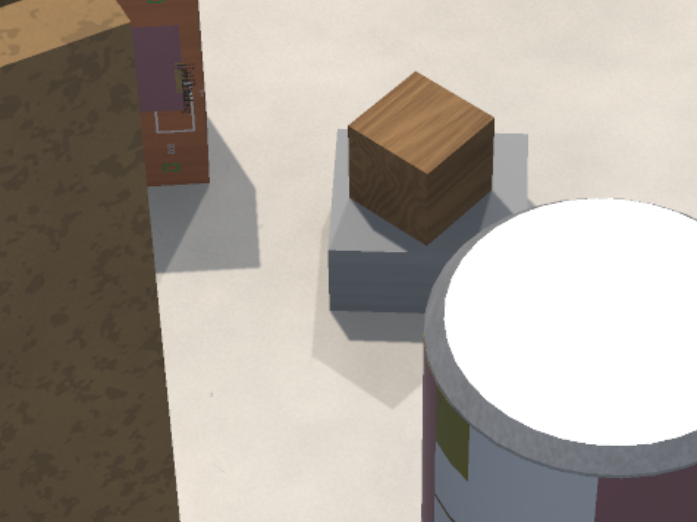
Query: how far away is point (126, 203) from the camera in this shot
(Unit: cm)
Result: ~46 centimetres.
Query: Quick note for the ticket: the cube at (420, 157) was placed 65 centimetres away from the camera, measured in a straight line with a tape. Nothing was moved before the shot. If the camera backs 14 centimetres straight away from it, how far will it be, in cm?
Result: 79 centimetres.
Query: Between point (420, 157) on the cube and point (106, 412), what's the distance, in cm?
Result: ~17 centimetres.
